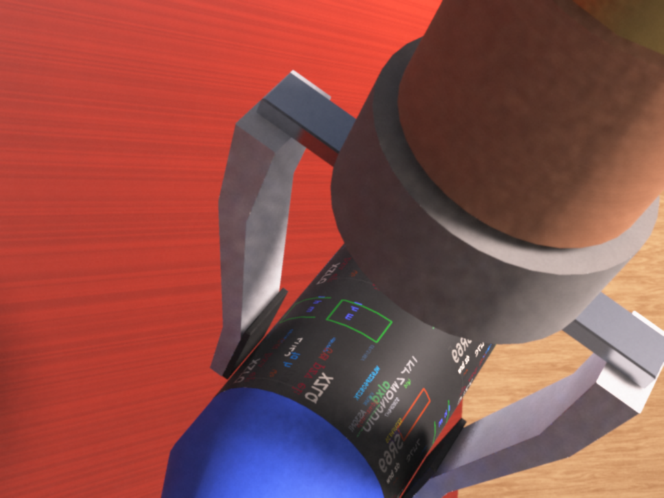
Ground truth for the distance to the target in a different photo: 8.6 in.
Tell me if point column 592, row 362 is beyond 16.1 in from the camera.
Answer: No.
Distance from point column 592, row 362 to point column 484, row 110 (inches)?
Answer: 4.1 in.
